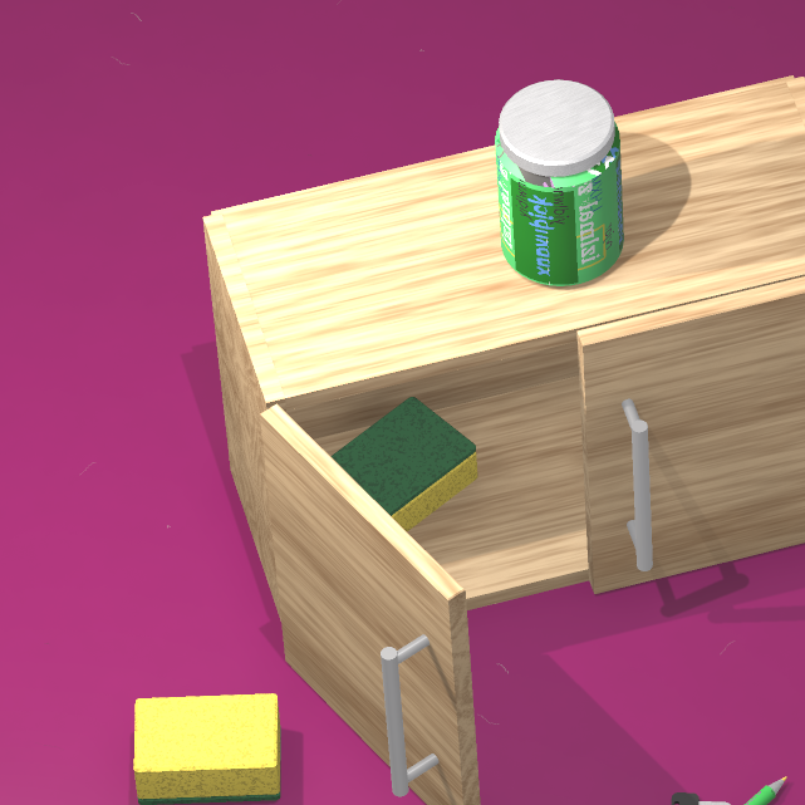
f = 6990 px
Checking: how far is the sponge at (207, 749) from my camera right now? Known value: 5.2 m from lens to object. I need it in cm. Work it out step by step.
Depth ~ 520.0 cm (as stated)
Answer: 520.0 cm
